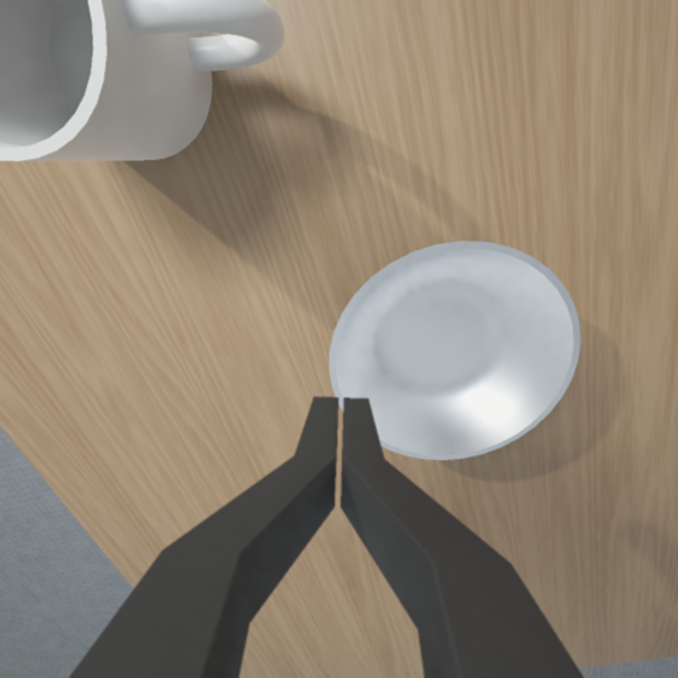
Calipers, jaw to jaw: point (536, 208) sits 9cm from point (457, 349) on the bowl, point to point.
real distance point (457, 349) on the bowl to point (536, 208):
9cm.
